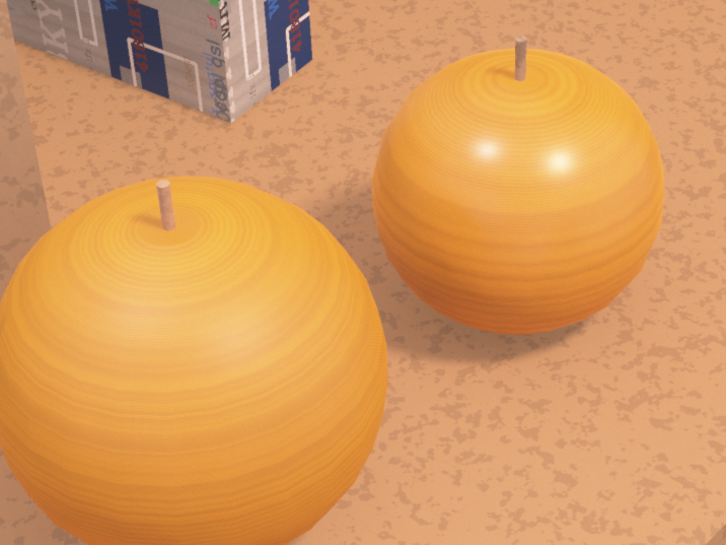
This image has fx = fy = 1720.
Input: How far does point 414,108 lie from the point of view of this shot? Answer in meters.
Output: 0.392 m
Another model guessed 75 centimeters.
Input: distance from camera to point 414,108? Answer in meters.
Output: 0.392 m
